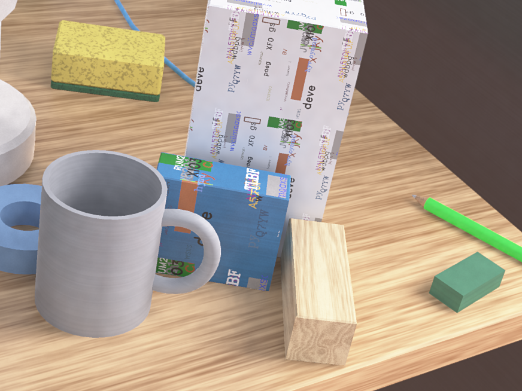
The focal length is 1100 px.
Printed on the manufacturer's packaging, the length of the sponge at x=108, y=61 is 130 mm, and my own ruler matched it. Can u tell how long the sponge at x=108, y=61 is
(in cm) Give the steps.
Actual span ≈ 13.0 cm (your figure)
So the length is 13.0 cm.
